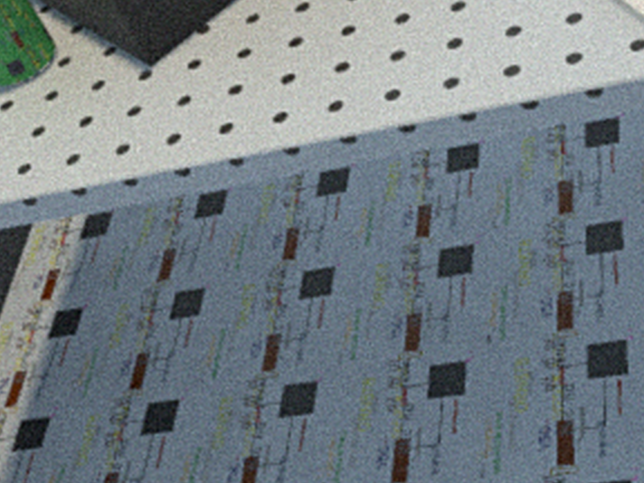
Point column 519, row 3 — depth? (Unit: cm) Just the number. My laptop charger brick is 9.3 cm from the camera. 112.8
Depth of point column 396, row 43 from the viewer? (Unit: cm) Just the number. 114.9
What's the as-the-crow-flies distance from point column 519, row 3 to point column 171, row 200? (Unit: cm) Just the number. 105
